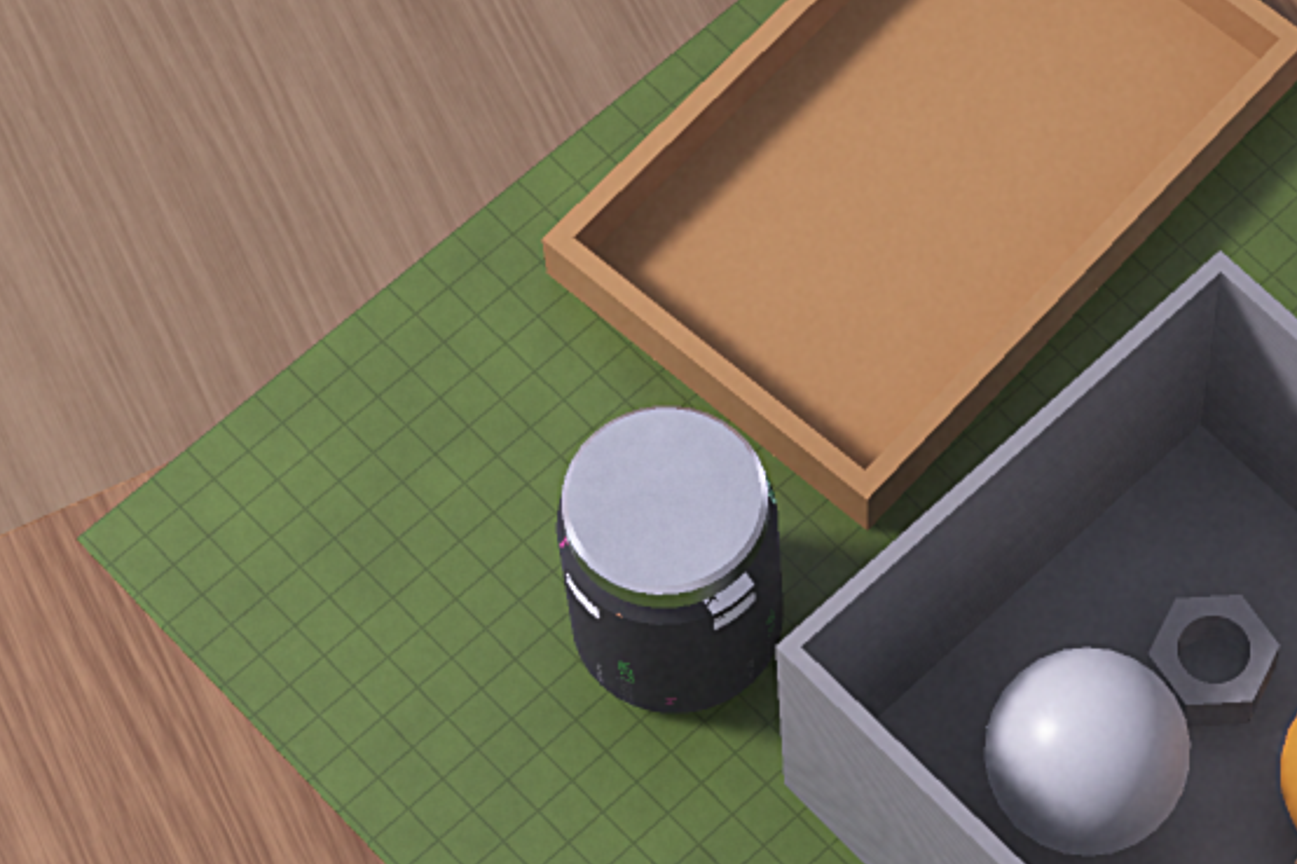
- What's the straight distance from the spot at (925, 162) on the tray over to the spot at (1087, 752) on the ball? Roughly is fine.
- 27 cm
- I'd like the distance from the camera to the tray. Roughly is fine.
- 165 cm
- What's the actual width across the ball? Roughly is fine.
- 6 cm
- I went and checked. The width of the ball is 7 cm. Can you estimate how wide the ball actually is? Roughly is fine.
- 7 cm
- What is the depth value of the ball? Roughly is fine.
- 158 cm
